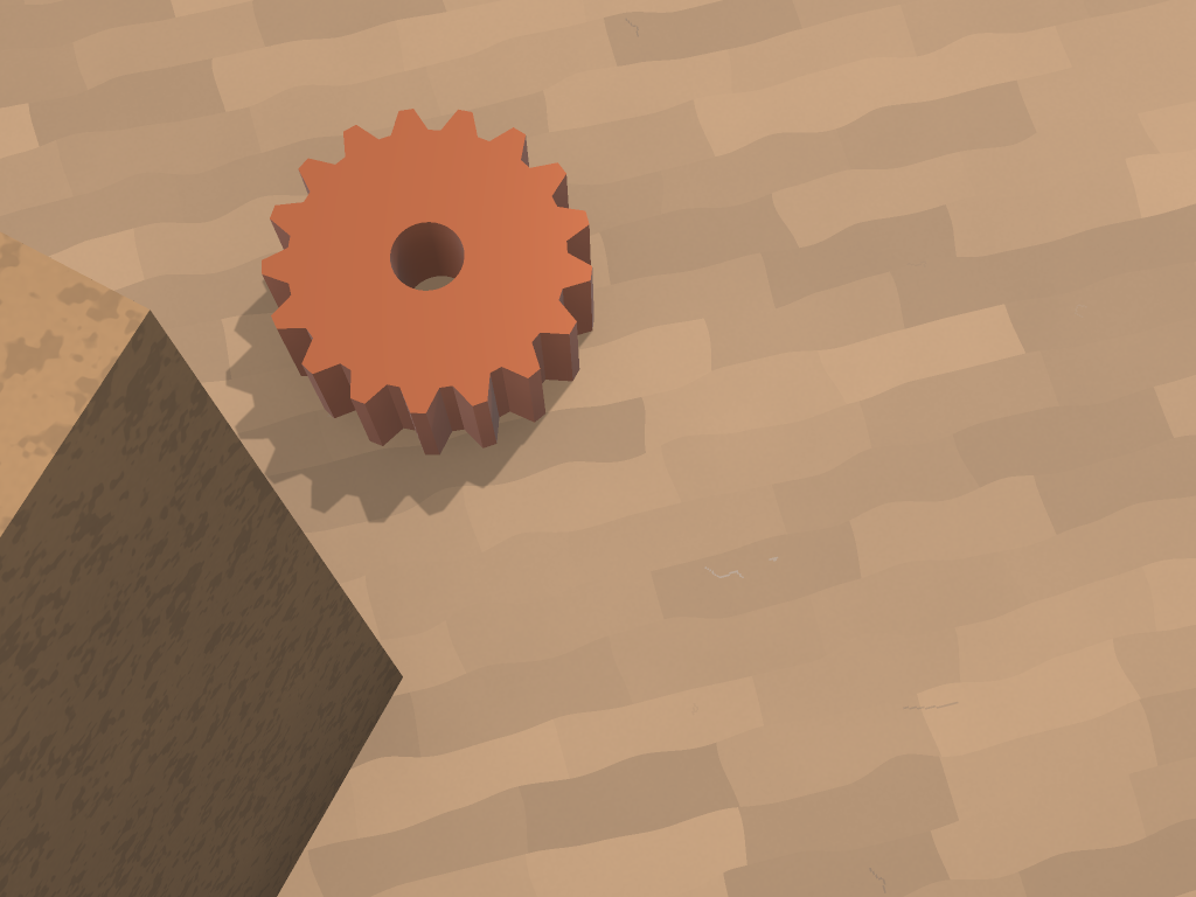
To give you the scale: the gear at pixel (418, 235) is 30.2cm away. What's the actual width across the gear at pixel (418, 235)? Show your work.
Distance ≈ 30.2 cm (your figure)
Edges: (289, 354), (571, 209)
Apparent size = √((571 − 289)² + (354 − 209)²) = 317 px
Focal length ≈ 1740 px
True size = distance × apparent size ÷ focal length = 30.2 × 317 ÷ 1740 = 5.5 cm
